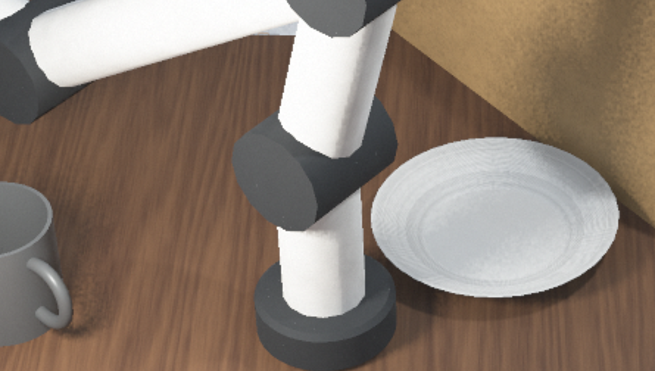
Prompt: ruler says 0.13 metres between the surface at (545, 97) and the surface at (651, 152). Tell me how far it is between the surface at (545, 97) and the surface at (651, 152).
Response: 0.13 metres

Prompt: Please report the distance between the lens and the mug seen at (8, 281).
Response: ~1.79 metres

